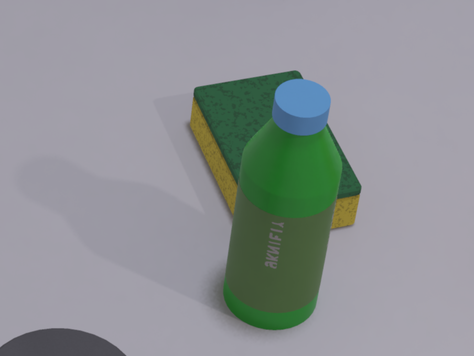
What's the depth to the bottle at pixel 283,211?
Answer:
Around 1138 millimeters.
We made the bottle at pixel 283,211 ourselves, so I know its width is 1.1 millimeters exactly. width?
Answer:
That 1.1 millimeters doesn't fit this picture. I'd estimate 54 millimeters.
